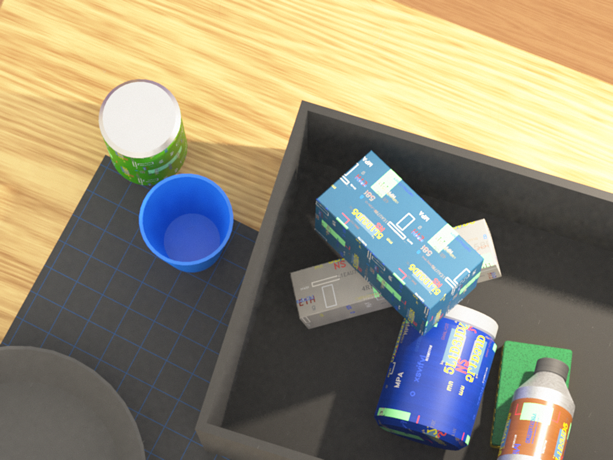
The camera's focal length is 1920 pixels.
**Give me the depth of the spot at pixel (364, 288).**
5.6 ft

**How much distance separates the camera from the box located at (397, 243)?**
5.4 ft

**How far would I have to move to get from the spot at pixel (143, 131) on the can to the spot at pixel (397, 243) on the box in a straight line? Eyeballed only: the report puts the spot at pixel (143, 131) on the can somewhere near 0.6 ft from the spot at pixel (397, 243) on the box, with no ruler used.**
0.8 ft

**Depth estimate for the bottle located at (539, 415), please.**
5.5 ft

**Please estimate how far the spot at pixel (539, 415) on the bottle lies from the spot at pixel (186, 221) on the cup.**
1.3 ft

